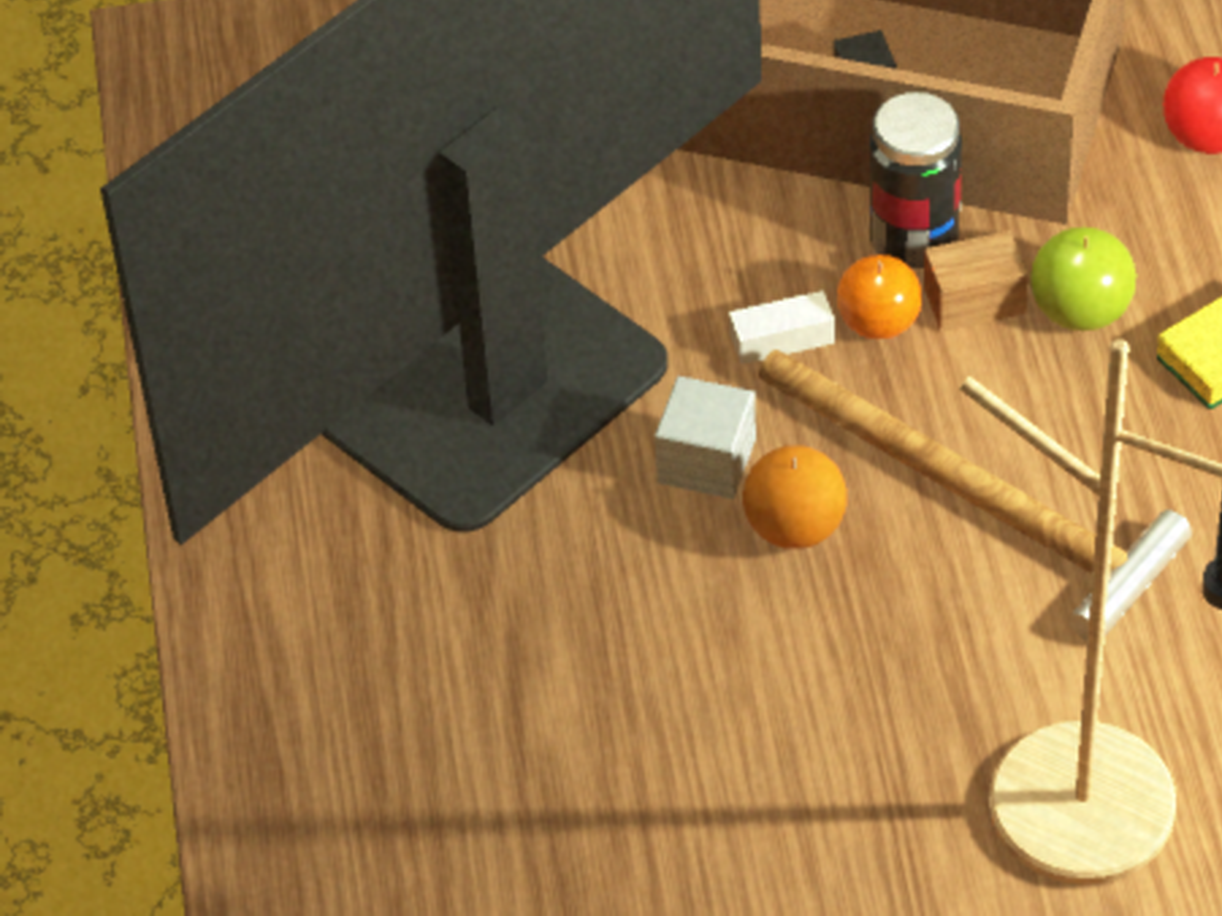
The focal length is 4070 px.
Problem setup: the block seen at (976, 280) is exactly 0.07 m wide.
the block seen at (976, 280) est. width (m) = 0.07
